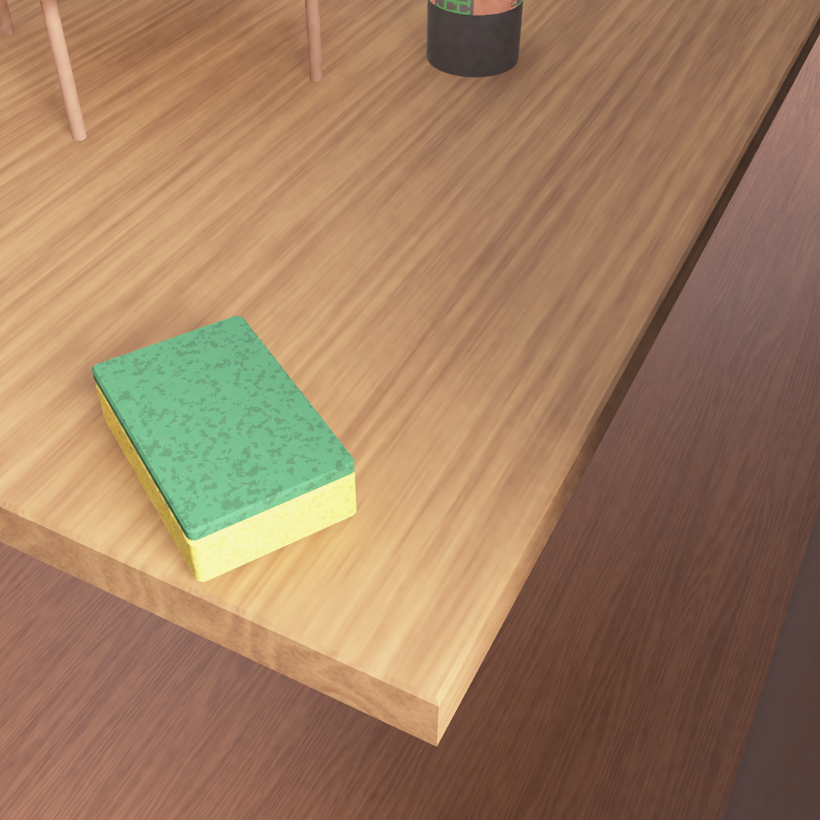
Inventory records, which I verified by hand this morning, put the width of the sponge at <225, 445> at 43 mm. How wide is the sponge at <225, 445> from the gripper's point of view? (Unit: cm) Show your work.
True size = 4.3 cm (given)
So the width is 4.3 cm.
